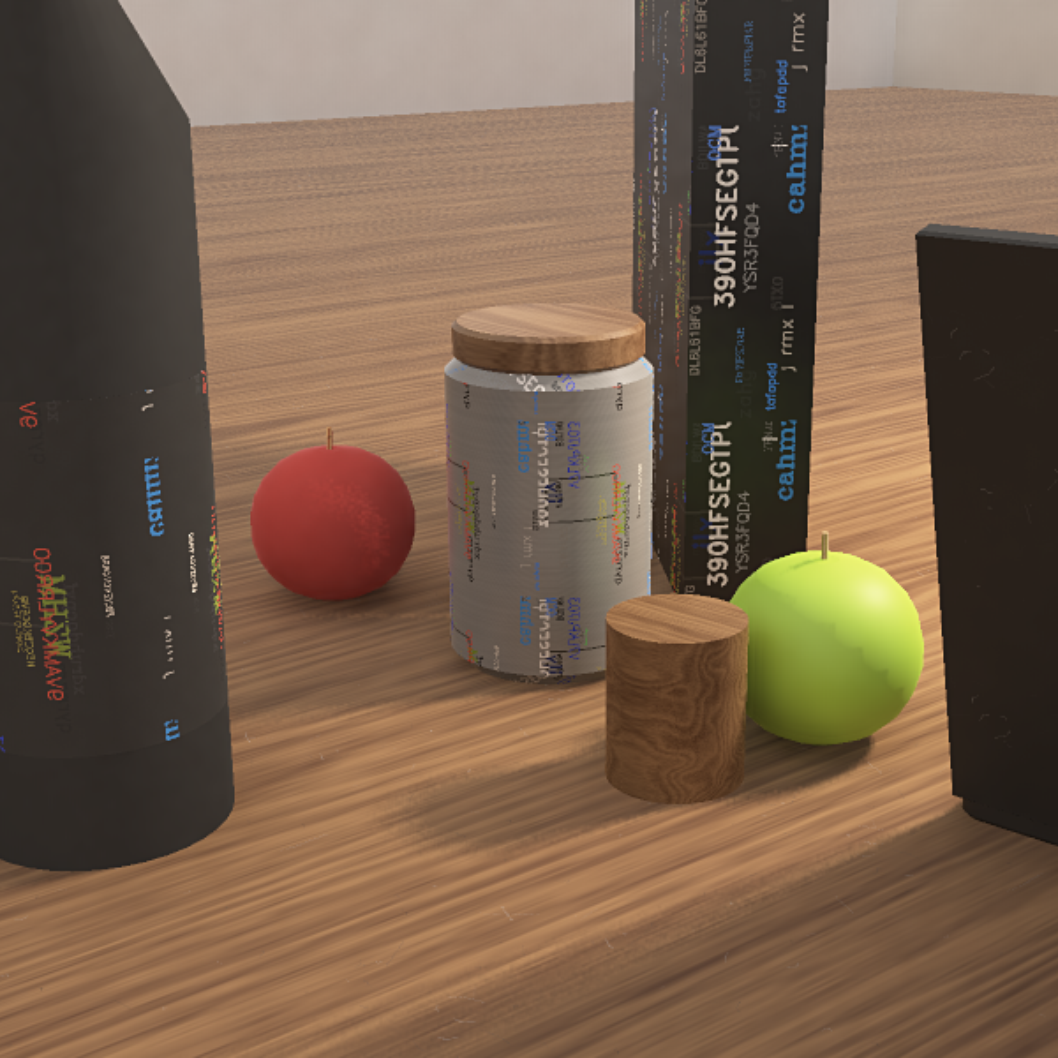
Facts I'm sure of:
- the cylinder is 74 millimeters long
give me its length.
74 millimeters.
